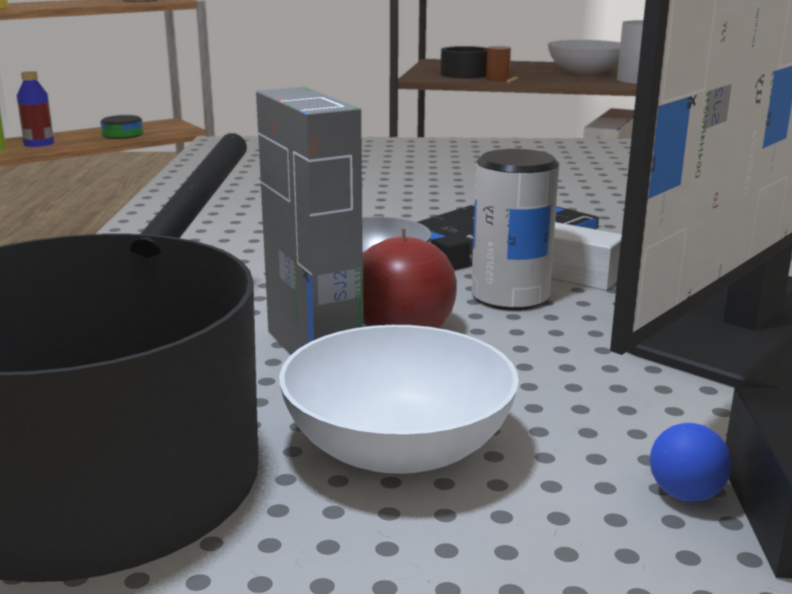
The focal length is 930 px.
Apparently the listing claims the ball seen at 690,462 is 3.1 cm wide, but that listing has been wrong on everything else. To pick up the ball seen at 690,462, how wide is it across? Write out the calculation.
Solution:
Depth ≈ 50.2 cm
Endpoints: (661, 433), (719, 491)
Span in the image = √((719 - 661)² + (491 - 433)²) = 82 px
Physical span = depth · span in the image / focal length = 50.2 · 82 / 930 = 4.4 cm
